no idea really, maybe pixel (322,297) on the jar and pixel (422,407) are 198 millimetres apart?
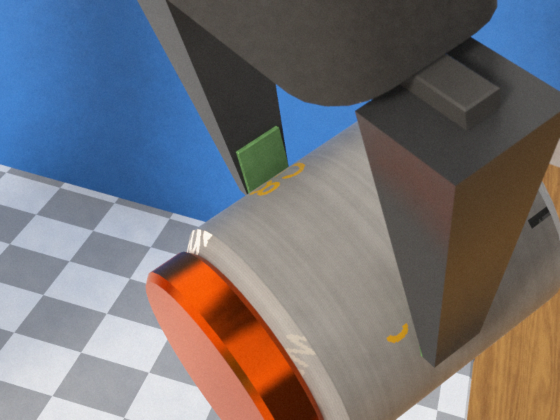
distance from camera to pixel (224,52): 310 millimetres
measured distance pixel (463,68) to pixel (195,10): 61 millimetres
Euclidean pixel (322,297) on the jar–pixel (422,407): 431 millimetres
